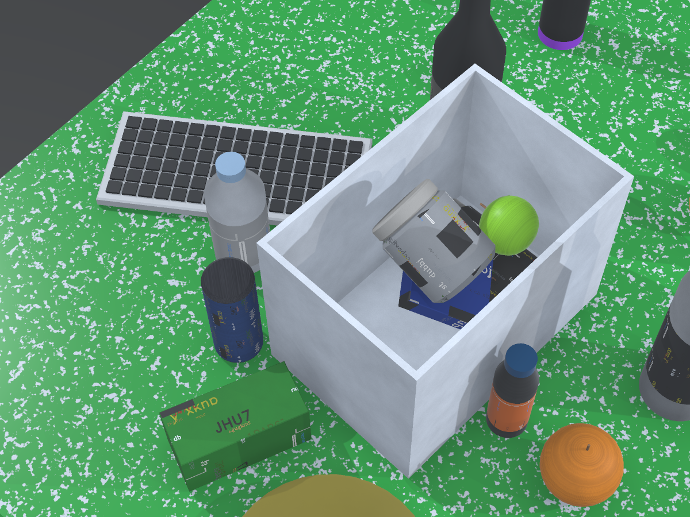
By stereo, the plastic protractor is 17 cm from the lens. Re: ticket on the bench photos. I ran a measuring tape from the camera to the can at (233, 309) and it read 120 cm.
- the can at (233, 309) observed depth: 120 cm
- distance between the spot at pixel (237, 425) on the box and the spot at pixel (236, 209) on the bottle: 22.3 cm
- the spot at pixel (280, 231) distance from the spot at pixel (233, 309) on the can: 11.7 cm
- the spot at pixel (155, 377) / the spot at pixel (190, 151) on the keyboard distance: 28.5 cm
